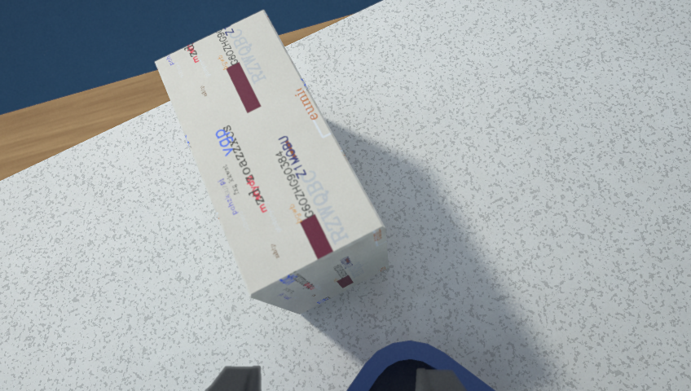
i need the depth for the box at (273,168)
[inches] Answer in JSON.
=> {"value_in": 6.3}
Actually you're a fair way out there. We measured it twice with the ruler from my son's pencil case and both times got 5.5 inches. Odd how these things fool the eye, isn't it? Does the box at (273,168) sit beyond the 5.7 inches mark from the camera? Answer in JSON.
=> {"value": false}
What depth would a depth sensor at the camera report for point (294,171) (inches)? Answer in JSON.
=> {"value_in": 5.5}
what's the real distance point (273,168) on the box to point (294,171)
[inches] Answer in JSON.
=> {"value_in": 0.3}
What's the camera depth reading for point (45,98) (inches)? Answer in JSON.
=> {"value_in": 47.3}
